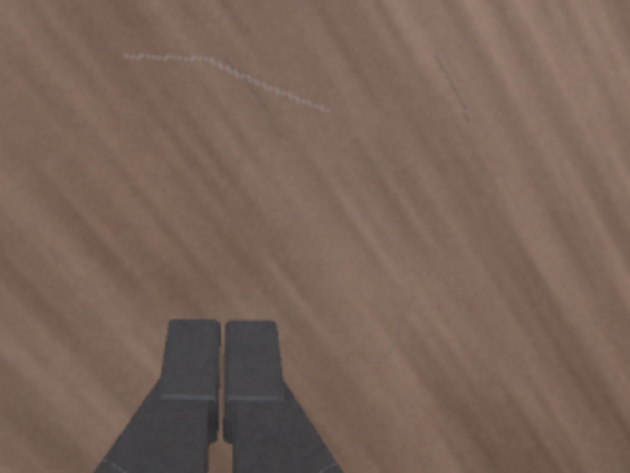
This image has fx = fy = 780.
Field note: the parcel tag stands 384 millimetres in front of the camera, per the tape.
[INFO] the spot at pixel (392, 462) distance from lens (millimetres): 188
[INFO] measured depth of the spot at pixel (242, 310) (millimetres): 159
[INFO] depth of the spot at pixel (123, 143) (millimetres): 137
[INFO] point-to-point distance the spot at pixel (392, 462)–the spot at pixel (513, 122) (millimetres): 82
